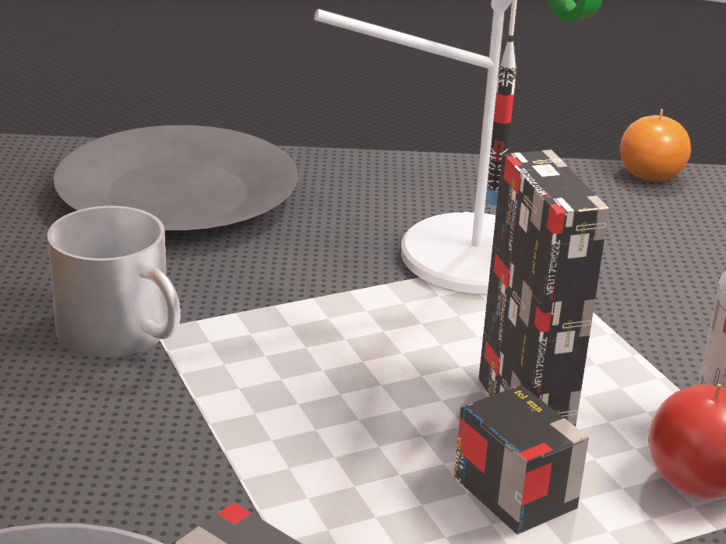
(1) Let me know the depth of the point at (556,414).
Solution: It's 33.5 inches away.
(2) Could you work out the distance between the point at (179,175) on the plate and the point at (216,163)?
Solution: roughly 1.7 inches
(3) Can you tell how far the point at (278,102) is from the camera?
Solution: Maybe 135.8 inches.
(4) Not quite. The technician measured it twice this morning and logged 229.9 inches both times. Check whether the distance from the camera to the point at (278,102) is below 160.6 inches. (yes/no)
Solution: No
